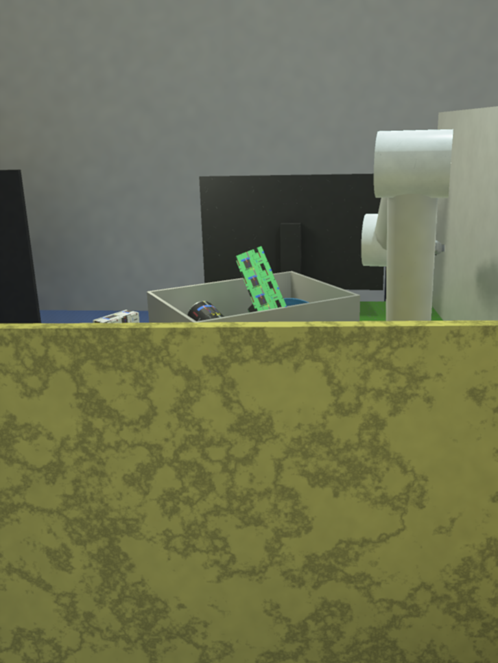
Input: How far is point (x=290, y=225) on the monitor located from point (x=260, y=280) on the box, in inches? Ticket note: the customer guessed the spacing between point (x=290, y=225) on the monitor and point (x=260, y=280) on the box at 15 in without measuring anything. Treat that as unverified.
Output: 15.9
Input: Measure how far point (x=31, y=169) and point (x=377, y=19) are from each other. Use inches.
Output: 97.7
